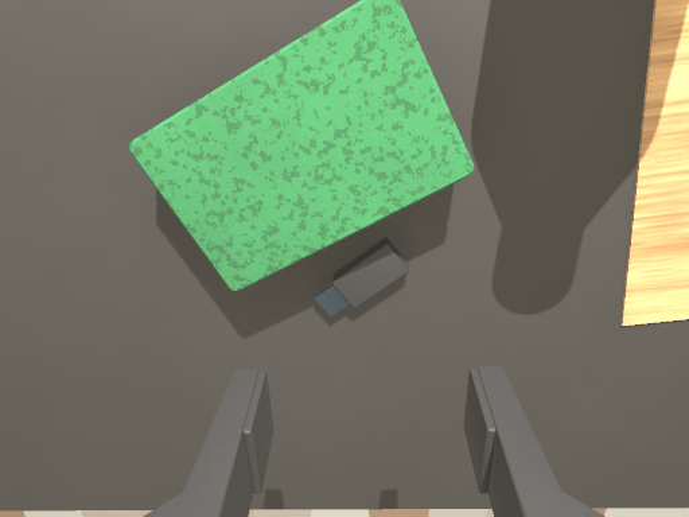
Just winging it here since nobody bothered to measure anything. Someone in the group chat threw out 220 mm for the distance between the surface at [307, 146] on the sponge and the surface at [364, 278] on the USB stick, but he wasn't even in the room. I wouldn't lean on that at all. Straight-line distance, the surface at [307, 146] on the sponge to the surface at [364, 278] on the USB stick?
67 mm
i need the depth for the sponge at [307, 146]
175 mm
